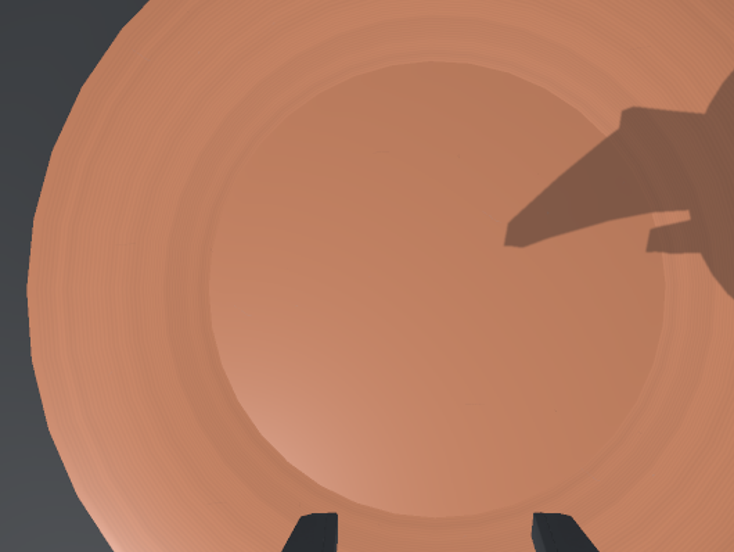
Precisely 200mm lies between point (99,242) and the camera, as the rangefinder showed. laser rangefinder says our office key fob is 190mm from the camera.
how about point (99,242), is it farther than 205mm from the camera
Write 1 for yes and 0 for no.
0
